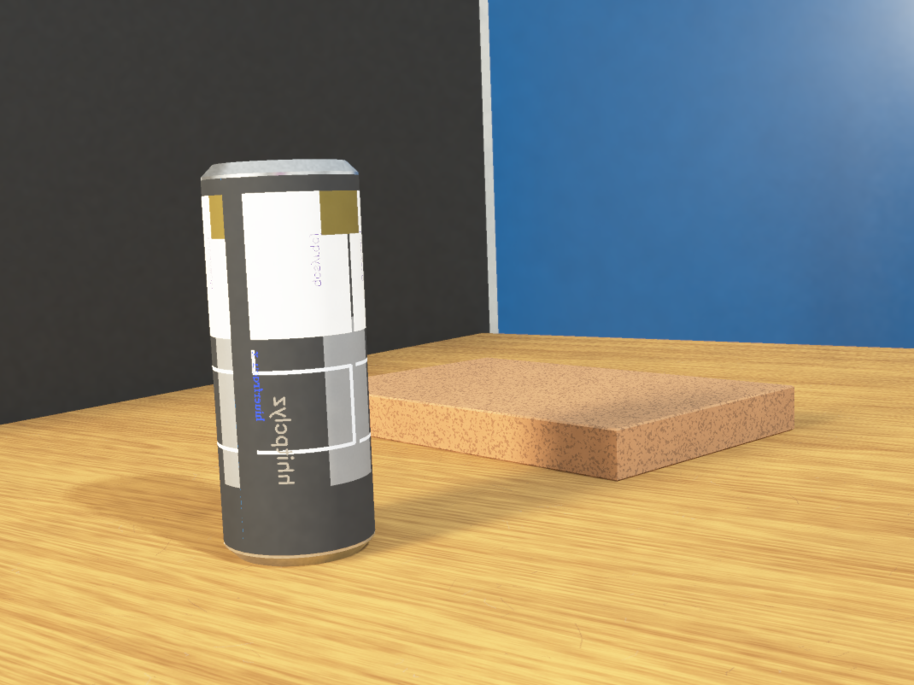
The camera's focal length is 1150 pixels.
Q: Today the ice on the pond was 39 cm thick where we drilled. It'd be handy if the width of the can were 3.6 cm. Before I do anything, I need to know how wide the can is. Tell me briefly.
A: Around 5.1 cm across.
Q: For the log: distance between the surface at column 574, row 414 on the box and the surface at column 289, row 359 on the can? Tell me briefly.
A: Around 18.6 cm.
